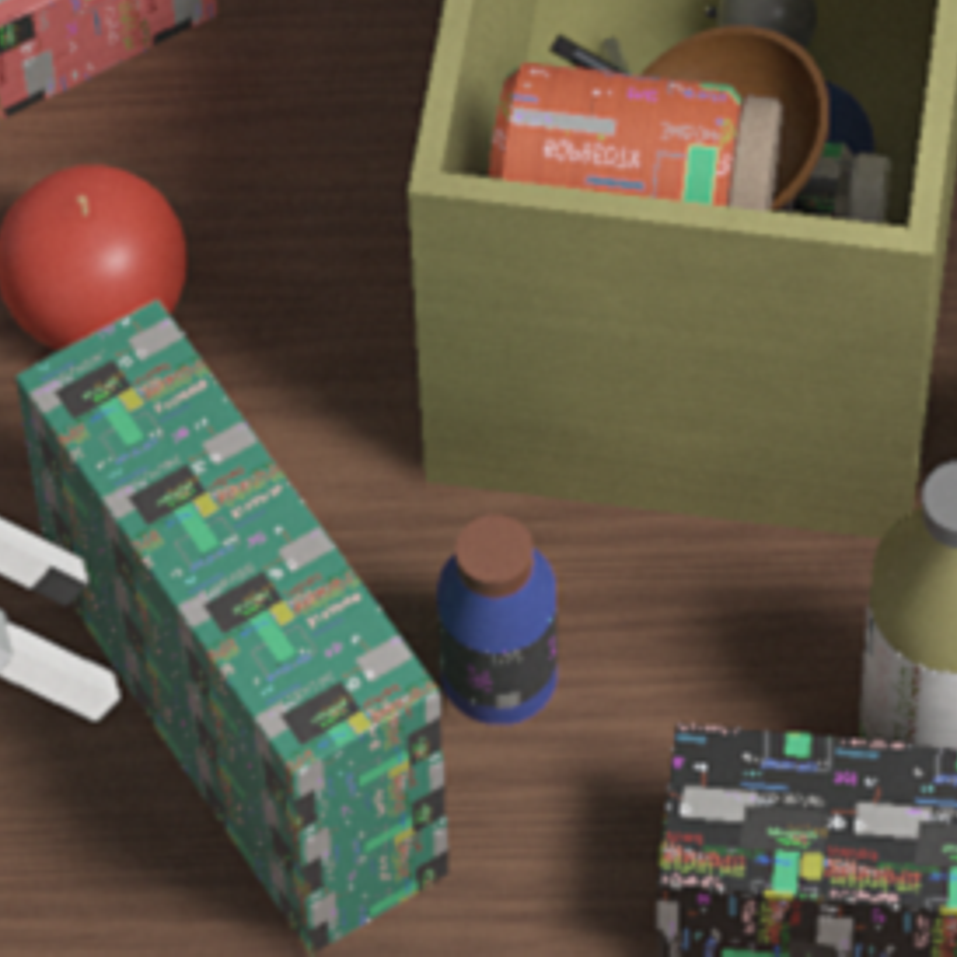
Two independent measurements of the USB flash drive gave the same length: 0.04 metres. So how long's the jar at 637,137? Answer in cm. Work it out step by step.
Depth ≈ 213.1 cm
Edges: (499, 119), (776, 152)
Span in the image = √((776 - 499)² + (152 - 119)²) = 279 px
Focal length ≈ 5570 px
Real span = depth × span in the image / focal length = 213.1 × 279 / 5570 = 10.7 cm
